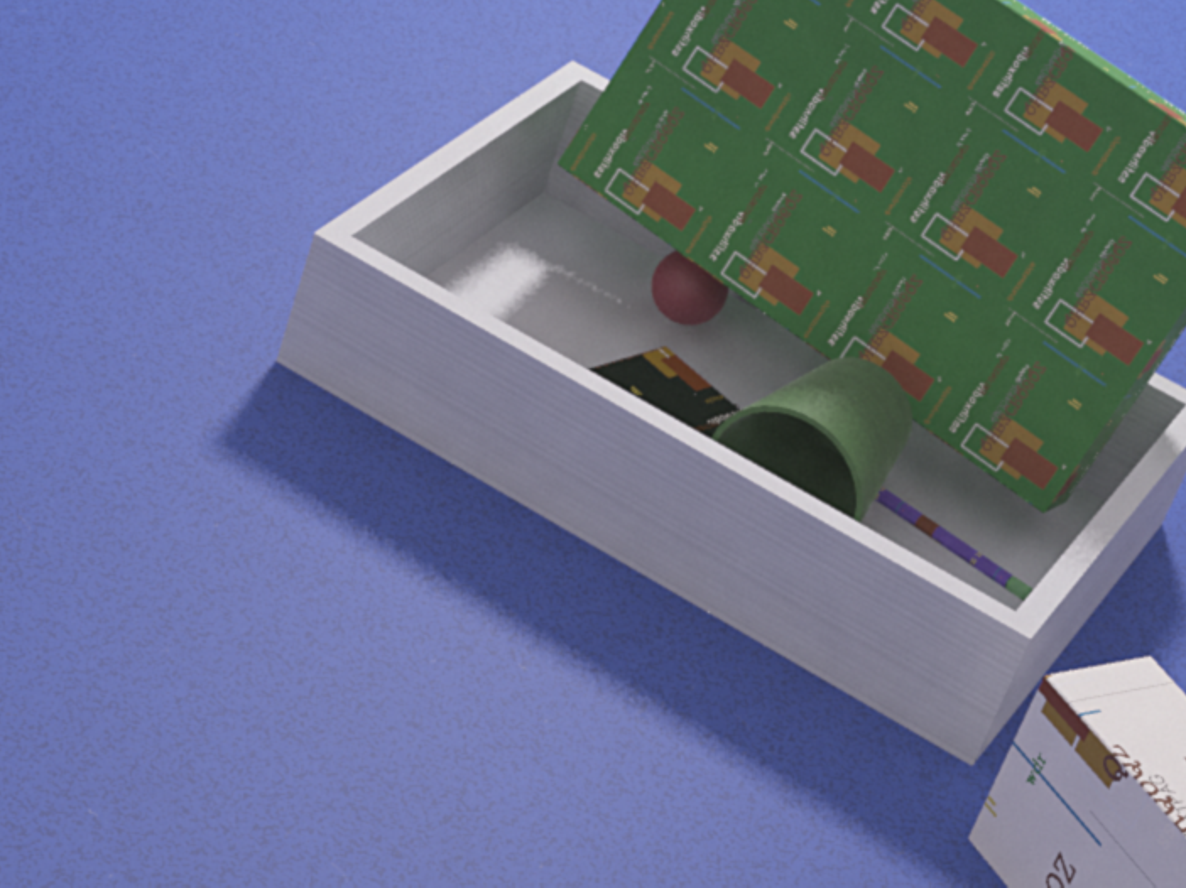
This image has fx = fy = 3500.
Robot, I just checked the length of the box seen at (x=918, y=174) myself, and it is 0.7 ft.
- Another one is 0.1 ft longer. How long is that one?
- 0.8 ft.
